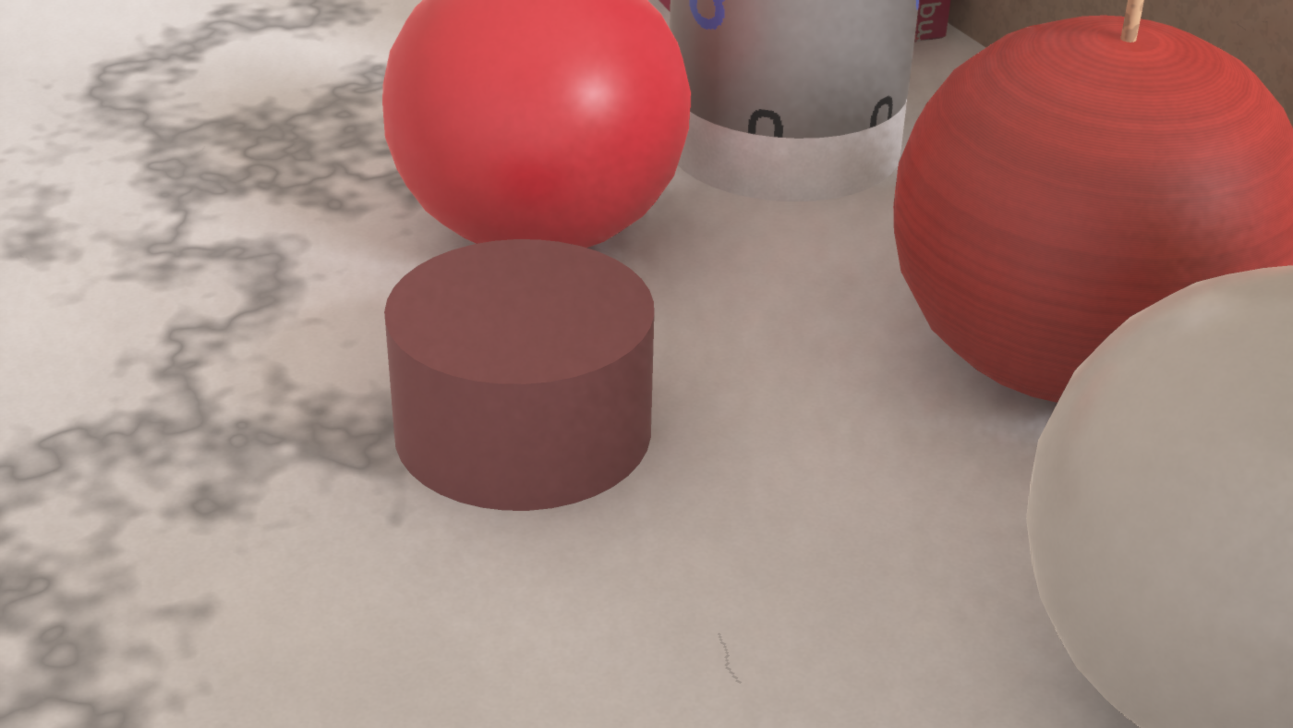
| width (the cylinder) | 0.042 metres |
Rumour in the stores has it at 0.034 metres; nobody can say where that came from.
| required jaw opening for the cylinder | 0.042 metres |
